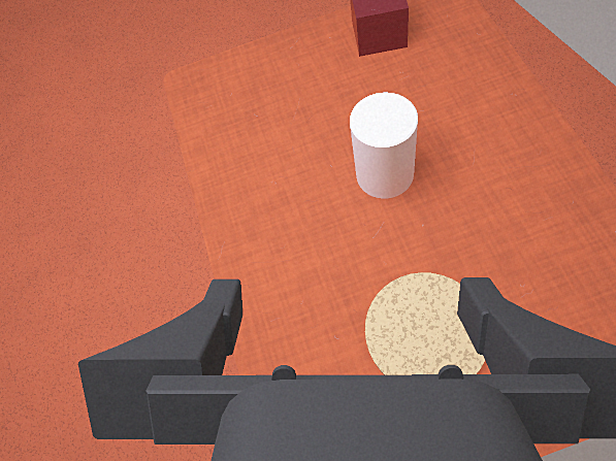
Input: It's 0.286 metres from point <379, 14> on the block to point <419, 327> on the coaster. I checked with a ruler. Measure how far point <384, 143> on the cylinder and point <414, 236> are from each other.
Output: Roughly 0.092 metres
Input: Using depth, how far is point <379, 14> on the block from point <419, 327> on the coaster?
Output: 0.286 metres
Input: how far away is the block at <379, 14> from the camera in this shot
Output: Roughly 0.467 metres
